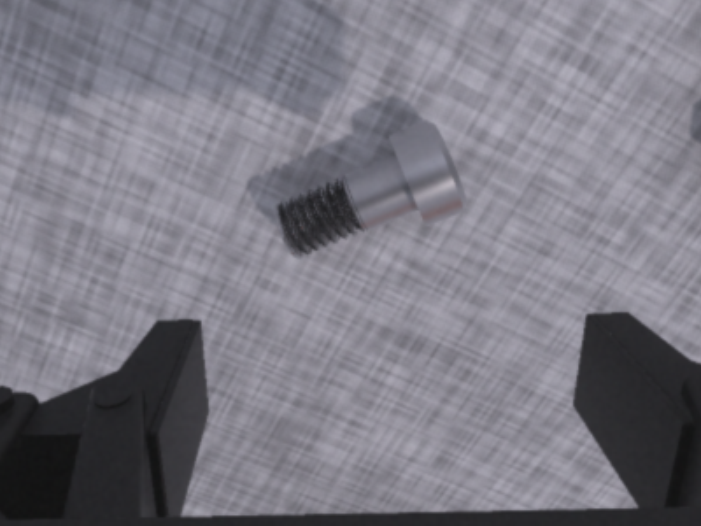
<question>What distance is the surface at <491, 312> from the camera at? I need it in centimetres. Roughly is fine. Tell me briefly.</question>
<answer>23 cm or so.</answer>
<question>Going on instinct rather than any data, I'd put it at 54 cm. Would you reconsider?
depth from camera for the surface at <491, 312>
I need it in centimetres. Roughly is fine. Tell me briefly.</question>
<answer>Approximately 23 cm.</answer>
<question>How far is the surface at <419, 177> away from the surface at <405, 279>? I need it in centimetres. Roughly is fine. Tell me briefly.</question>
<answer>Looks like 6 cm.</answer>
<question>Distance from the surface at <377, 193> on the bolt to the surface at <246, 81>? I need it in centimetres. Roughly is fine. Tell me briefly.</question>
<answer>About 6 cm.</answer>
